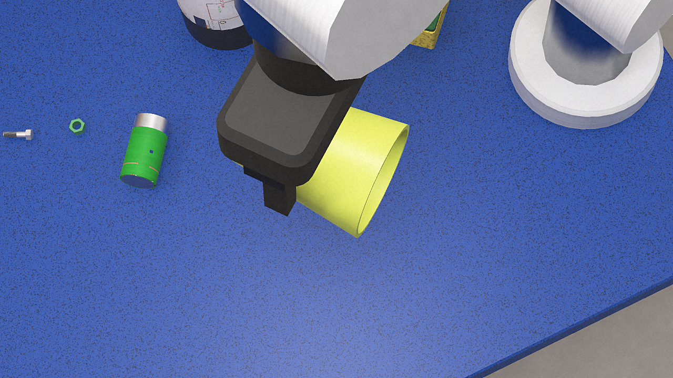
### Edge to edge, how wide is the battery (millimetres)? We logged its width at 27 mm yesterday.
27 mm

